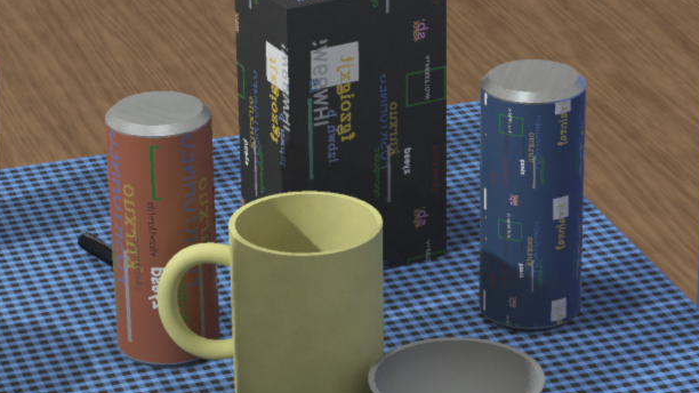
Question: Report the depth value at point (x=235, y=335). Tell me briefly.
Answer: About 1.34 m.

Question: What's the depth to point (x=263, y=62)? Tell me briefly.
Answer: 1.44 m or so.

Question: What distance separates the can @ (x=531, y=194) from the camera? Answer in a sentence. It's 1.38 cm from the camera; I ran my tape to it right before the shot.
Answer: About 1.38 m, going by the photo. Is 1.38 cm a typo?

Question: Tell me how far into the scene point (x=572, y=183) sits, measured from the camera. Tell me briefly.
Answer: Somewhere near 1.39 m.

